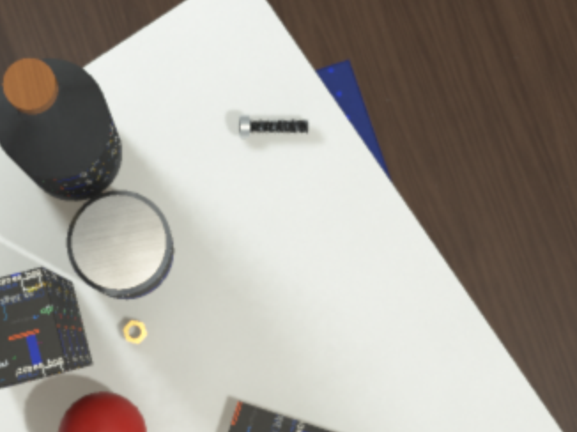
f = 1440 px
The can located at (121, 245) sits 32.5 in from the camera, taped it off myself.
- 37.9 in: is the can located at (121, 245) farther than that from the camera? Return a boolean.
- false
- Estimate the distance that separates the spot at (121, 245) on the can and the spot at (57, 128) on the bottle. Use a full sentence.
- The 3D distance between the spot at (121, 245) on the can and the spot at (57, 128) on the bottle comes to 4.6 in.
